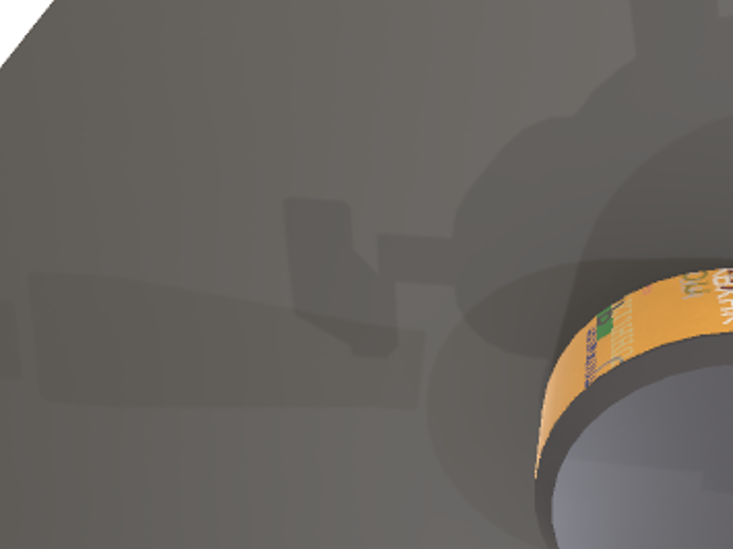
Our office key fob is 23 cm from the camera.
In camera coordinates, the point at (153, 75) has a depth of 19.7 cm.
